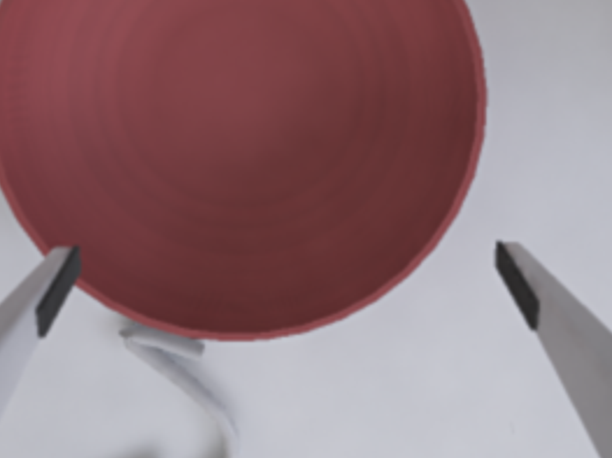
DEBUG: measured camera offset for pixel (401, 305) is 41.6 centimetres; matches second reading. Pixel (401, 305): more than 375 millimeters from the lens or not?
Yes
